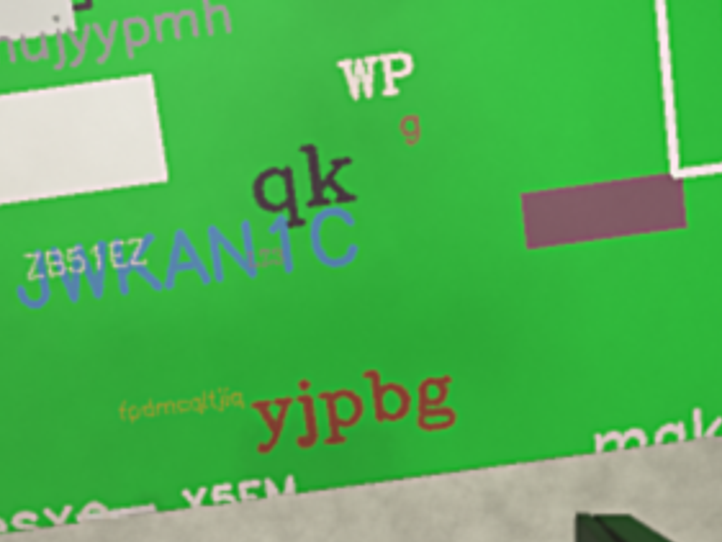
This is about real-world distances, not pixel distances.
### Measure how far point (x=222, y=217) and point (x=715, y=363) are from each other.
8 inches.

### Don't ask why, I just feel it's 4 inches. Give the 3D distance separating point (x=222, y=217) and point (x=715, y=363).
8 inches.

